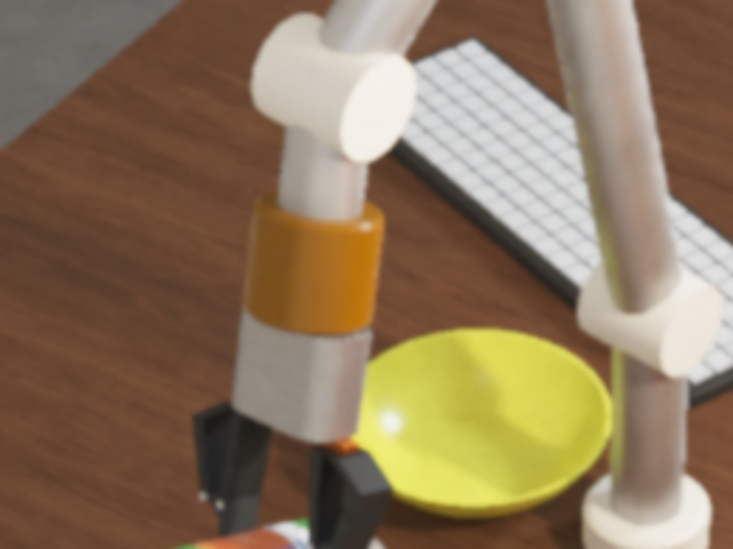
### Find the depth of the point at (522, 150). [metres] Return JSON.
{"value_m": 3.2}

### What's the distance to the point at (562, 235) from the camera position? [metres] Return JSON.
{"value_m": 3.1}

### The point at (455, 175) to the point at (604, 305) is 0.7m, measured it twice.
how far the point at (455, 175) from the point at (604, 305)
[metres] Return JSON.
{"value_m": 0.7}

